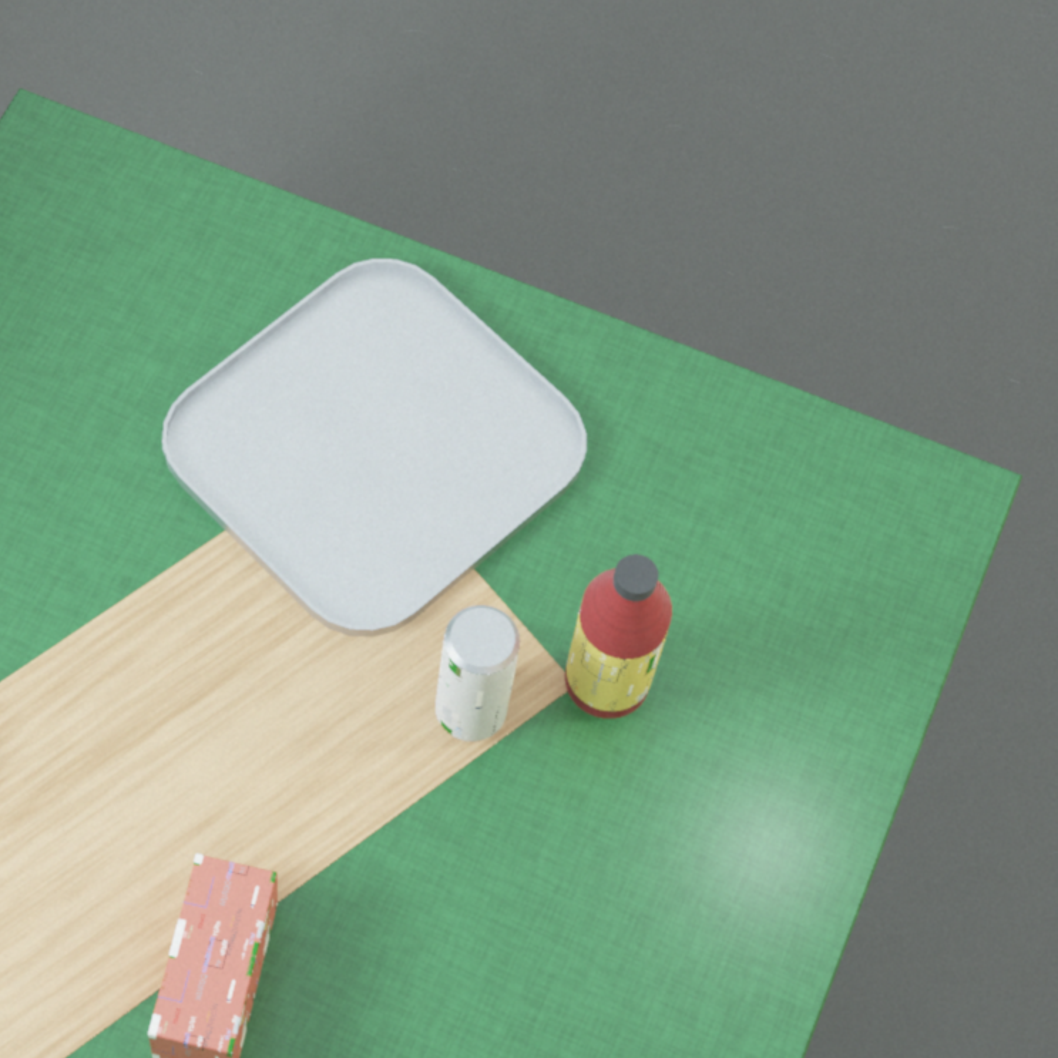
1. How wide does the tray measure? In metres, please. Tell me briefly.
Looks like 0.28 metres.
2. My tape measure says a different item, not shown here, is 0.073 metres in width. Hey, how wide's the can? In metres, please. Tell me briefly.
0.05 metres wide.
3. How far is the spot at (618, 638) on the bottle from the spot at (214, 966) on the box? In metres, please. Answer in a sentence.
My estimate is 0.36 metres.
